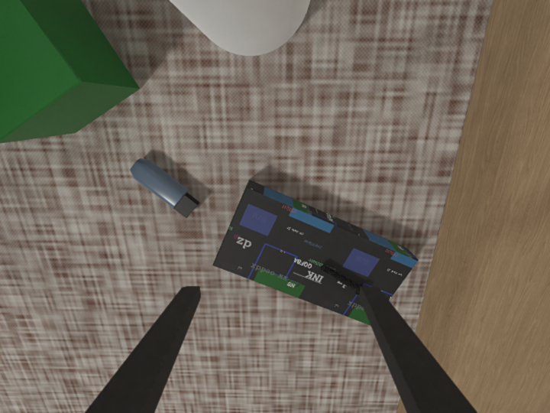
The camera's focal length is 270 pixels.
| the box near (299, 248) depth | 22 centimetres. |
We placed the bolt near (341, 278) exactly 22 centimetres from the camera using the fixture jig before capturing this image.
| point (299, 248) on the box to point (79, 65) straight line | 18 centimetres. |
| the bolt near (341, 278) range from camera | 22 centimetres. |
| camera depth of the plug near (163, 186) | 21 centimetres. |
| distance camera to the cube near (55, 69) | 14 centimetres. |
